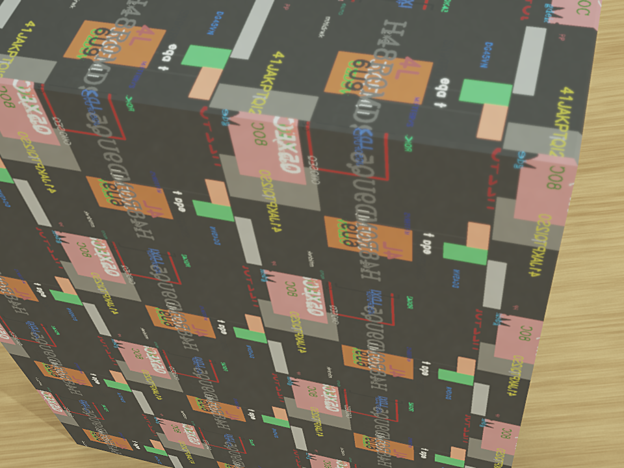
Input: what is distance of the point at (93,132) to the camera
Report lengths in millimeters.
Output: That's 178 millimeters.
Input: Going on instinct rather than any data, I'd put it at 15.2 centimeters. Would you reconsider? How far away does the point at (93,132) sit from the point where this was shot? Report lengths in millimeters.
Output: Maybe 178 millimeters.
